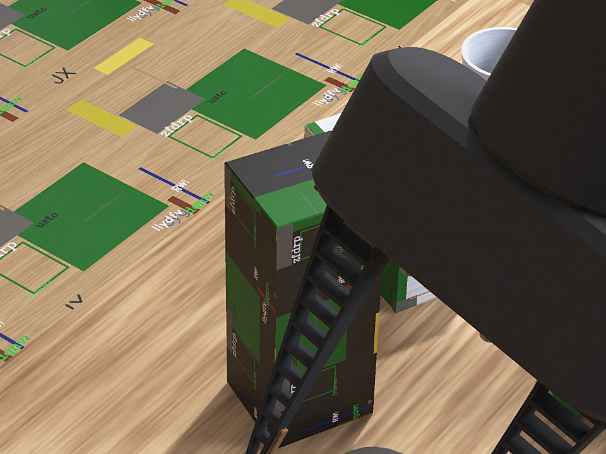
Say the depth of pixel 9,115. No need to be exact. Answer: Its depth is about 101 inches.
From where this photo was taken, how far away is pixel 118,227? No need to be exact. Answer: 93 inches, roughly.
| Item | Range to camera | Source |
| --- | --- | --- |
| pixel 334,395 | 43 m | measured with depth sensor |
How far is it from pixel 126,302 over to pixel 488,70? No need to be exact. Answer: Straight line: 13 inches.
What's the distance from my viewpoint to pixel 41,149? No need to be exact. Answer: Pixel 41,149 sits about 99 inches away.
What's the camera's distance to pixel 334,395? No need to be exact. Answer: 43 m can't be right. It looks like about 43 inches.
